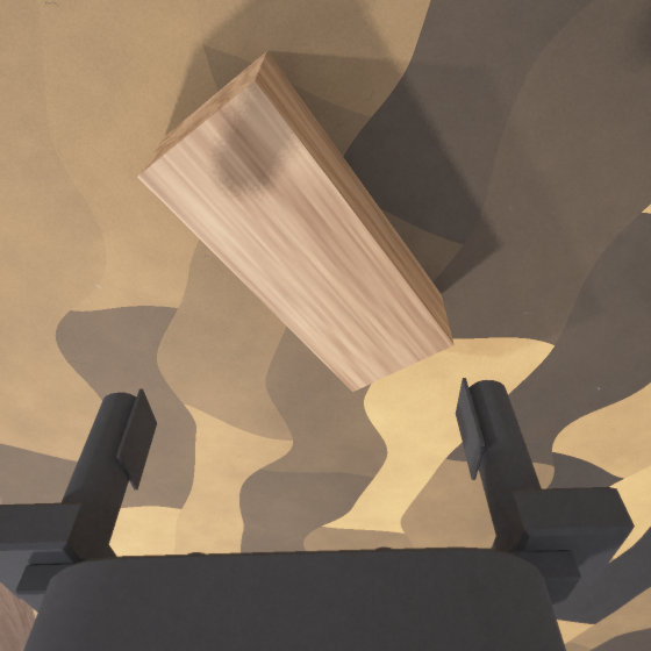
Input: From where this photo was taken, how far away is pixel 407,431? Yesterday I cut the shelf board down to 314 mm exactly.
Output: 286 mm
